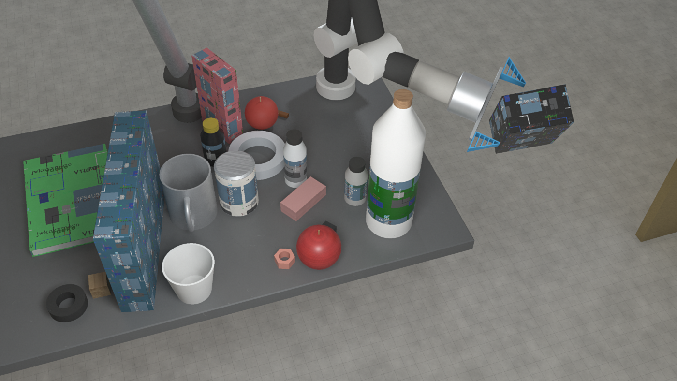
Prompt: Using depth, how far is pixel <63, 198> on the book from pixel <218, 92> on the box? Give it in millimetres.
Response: 354

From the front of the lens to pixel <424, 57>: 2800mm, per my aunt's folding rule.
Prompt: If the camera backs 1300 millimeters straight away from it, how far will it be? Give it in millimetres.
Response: 4100

